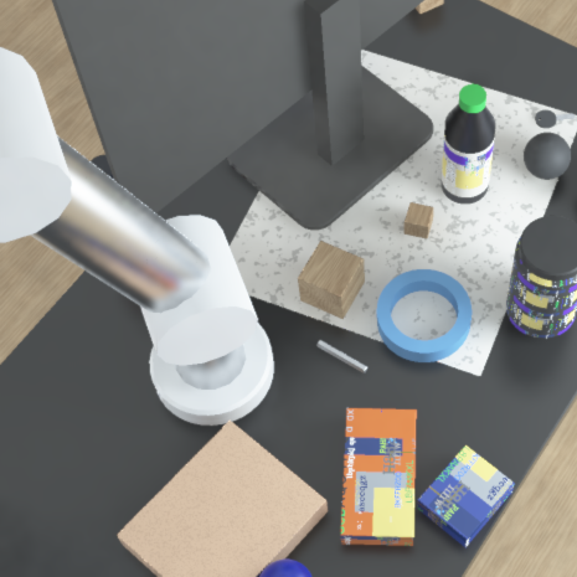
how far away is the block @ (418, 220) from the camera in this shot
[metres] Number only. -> 1.43
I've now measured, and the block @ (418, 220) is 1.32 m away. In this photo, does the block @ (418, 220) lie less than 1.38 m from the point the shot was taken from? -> yes
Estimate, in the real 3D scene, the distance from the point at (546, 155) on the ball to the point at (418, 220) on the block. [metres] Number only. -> 0.16
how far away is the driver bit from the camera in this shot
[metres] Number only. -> 1.26
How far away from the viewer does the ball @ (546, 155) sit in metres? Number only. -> 1.34
